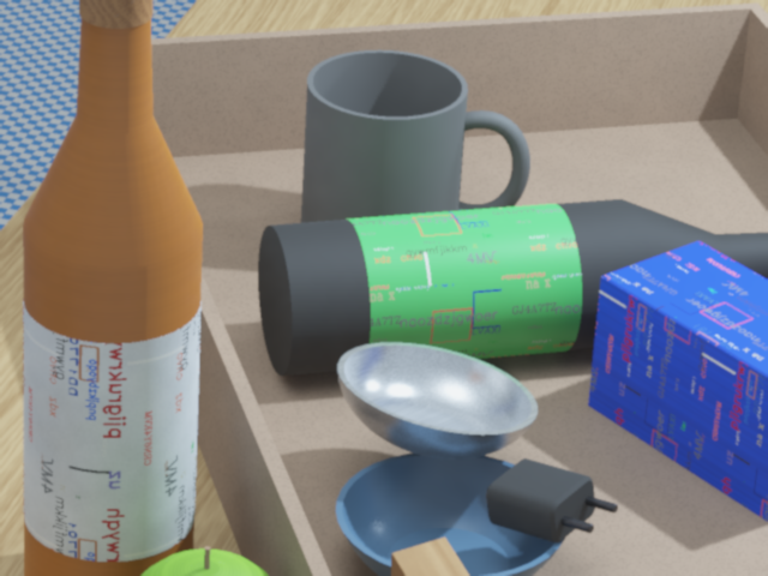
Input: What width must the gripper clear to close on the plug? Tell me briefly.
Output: That'd be about 5 cm.
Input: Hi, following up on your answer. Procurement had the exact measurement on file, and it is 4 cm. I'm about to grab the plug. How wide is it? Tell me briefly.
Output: According to the information above, 4 cm.
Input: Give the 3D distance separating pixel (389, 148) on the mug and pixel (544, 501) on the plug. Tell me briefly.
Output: 25 cm
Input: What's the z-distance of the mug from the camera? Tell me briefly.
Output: That's 135 cm.
